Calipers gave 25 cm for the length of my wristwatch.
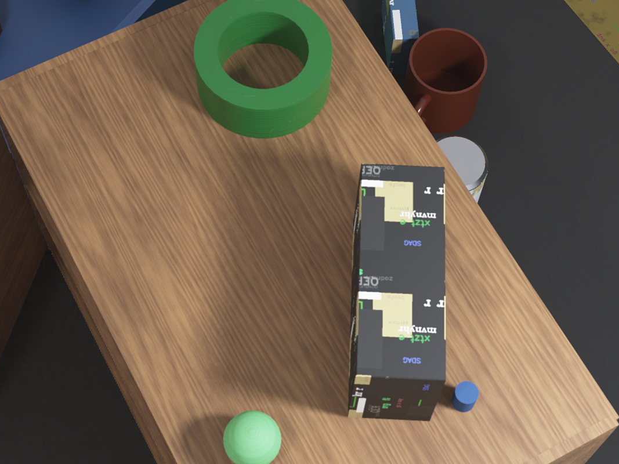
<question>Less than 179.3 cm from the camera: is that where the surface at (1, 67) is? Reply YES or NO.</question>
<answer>YES</answer>
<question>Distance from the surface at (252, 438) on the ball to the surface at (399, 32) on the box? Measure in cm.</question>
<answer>64.2</answer>
